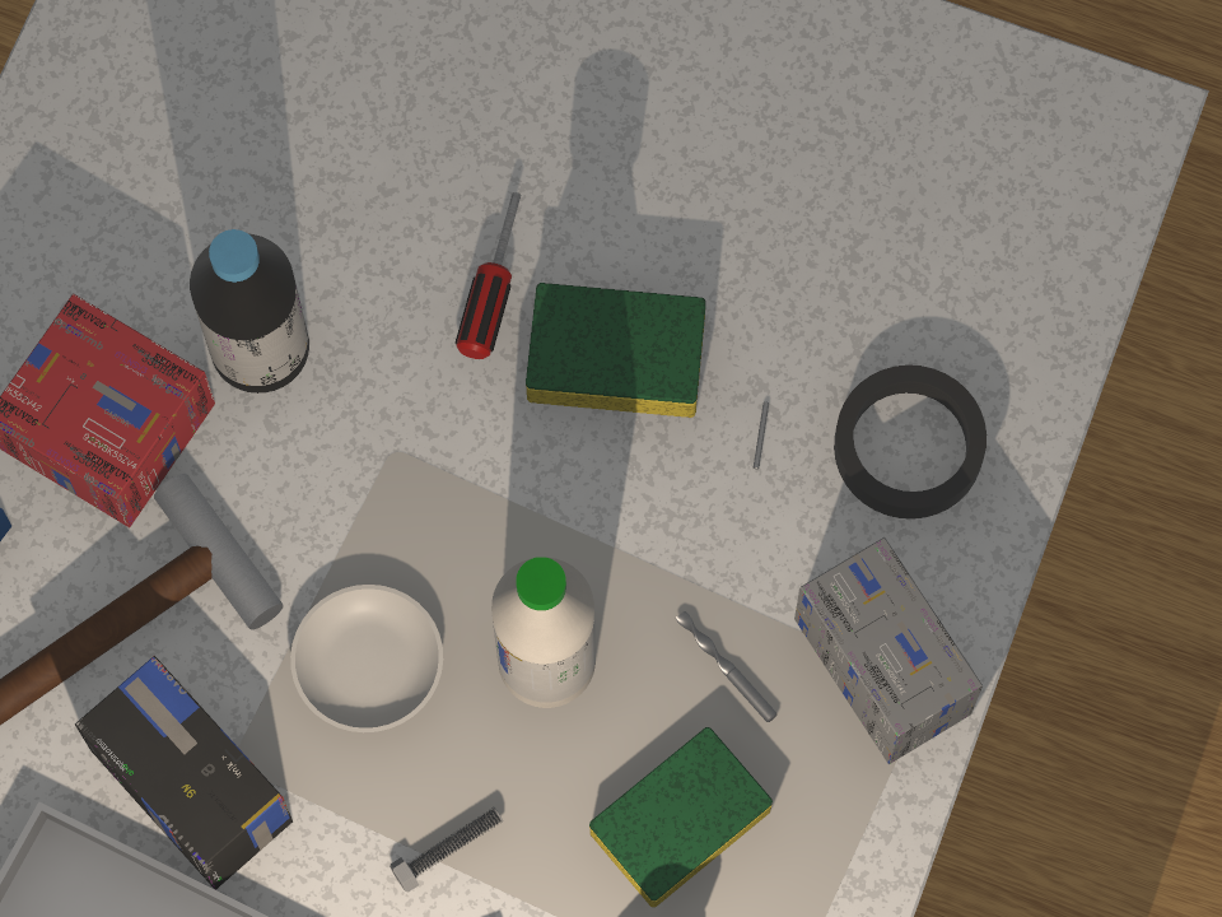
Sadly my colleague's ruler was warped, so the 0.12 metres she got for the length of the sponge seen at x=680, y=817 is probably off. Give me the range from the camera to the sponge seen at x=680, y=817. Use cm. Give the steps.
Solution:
Actual size ≈ 10.2 cm
Endpoints: (619, 867), (742, 765)
Size in pixels = √((742 - 619)² + (867 - 765)²) = 160 px
Focal length ≈ 3570 px
Distance from the camera = focal length × actual size / size in pixels = 3570 × 10.2 / 160 = 227.6 cm
